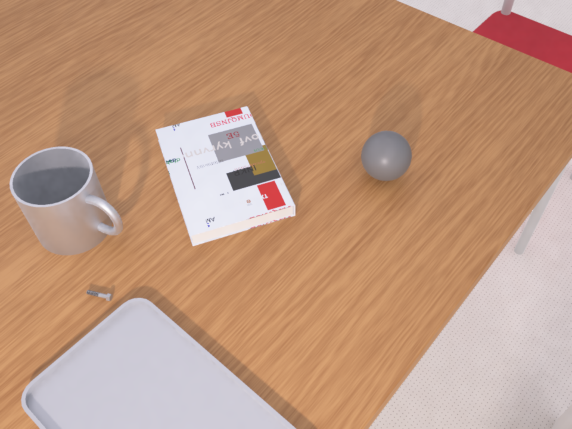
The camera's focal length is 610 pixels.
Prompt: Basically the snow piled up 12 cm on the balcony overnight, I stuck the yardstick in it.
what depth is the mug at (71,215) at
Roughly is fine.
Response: About 65 cm from the camera.

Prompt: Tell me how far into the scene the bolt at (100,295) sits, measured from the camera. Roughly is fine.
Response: Its depth is about 66 cm.

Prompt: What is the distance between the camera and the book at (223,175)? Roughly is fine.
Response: The book at (223,175) sits about 75 cm away.

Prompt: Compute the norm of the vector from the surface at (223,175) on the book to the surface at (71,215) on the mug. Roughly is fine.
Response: Somewhere around 19 cm.

